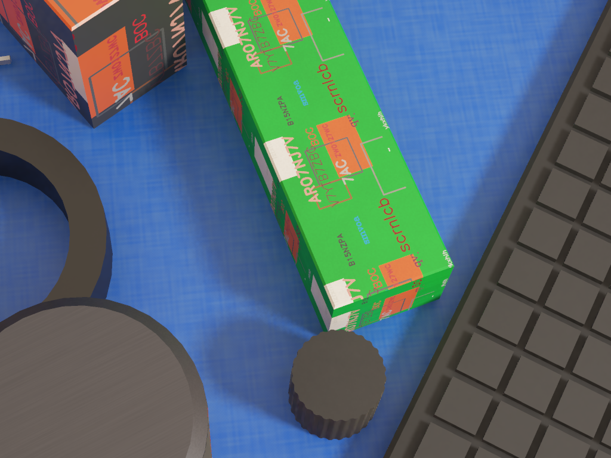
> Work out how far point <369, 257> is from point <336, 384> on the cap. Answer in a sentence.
Point <336, 384> on the cap and point <369, 257> are 1.8 in apart.
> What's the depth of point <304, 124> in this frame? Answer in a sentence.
The camera is separated from point <304, 124> by 18 in.
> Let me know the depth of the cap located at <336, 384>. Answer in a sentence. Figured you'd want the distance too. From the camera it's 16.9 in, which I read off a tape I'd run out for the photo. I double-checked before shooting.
The camera is separated from the cap located at <336, 384> by 16.9 in.
